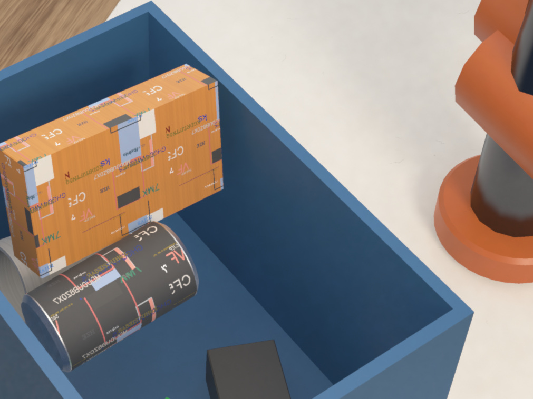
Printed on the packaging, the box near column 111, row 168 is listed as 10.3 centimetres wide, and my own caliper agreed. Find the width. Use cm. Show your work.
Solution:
Physical size ≈ 10.3 cm (your figure)
Answer: 10.3 cm
